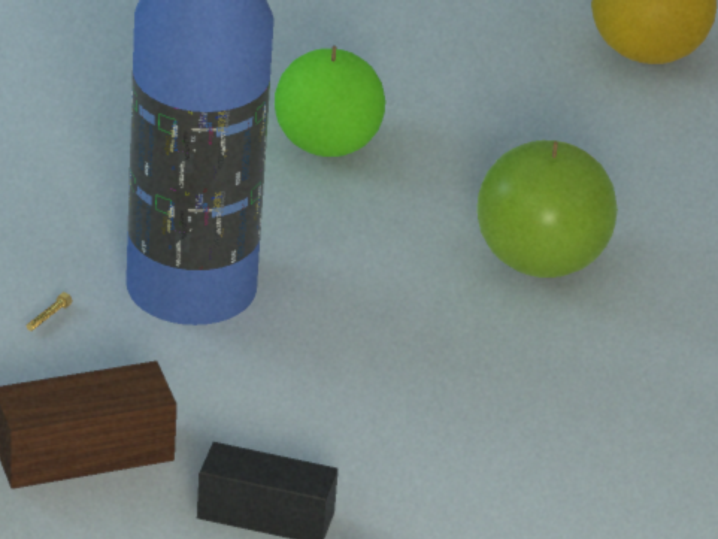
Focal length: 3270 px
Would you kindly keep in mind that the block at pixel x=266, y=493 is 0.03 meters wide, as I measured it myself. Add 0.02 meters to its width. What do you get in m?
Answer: 0.05
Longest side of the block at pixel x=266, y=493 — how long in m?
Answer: 0.05
